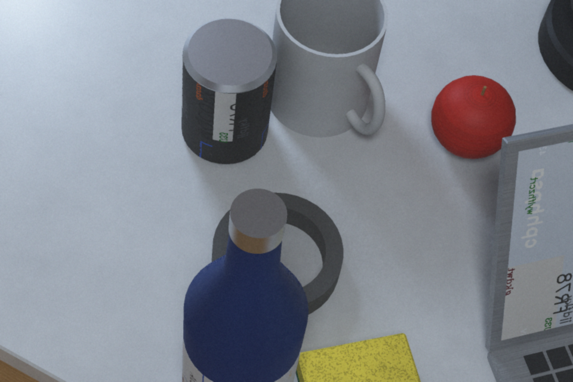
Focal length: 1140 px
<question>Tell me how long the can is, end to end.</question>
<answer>Around 12.5 cm</answer>
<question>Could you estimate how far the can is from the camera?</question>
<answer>Around 87.6 cm</answer>
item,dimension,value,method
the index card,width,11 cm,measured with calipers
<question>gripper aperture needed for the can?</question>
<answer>Around 7.2 cm</answer>
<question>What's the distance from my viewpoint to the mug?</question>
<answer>Around 92.1 cm</answer>
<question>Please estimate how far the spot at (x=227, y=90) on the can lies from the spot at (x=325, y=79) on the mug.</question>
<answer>Around 9 cm</answer>
